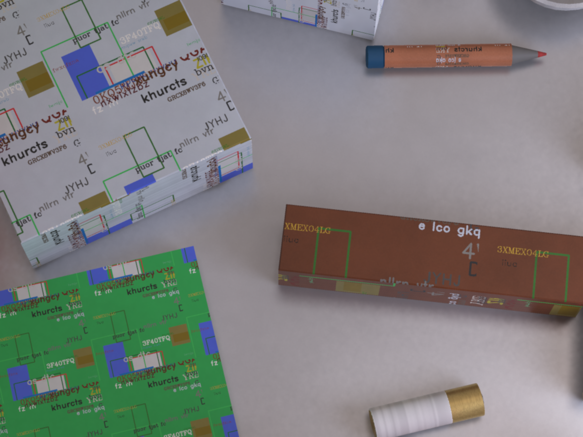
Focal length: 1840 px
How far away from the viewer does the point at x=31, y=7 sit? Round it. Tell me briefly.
Approximately 1.17 m.

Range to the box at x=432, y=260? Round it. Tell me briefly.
About 1.15 m.

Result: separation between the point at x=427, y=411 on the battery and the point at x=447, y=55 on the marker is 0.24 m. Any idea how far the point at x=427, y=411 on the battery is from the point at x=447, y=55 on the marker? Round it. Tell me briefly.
0.24 m, going by the figure you gave.

